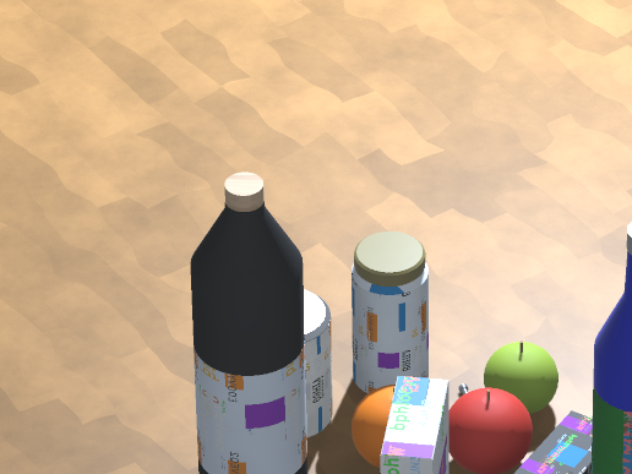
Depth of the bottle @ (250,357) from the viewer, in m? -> 4 m
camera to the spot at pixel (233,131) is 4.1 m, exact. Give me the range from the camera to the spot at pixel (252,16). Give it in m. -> 4.2 m
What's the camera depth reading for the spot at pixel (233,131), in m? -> 4.1 m
